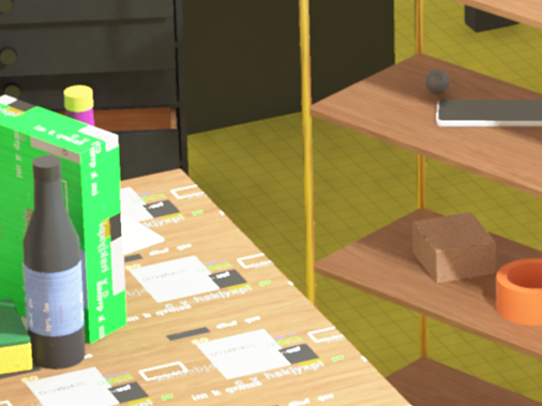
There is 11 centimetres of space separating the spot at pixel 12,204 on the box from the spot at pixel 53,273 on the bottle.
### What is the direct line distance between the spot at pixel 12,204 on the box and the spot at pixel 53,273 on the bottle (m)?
0.11 meters

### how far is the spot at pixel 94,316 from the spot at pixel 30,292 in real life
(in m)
About 0.08 meters

